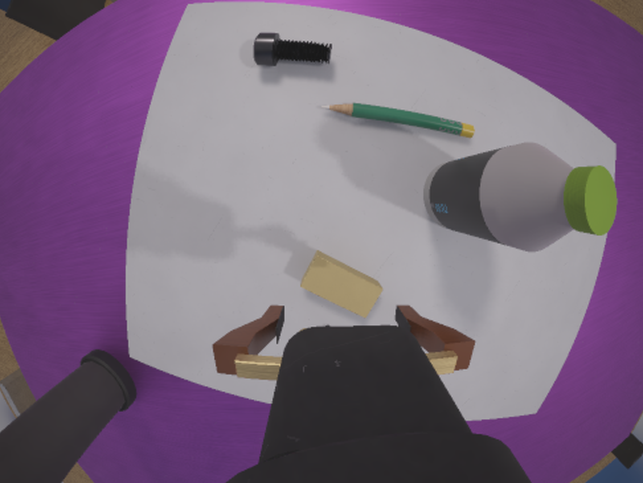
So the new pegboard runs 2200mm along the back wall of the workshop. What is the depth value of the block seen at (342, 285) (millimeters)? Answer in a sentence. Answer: It's 219mm away.
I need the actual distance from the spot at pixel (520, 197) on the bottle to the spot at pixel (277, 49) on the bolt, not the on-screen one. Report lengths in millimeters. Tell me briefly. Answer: Close to 209mm.
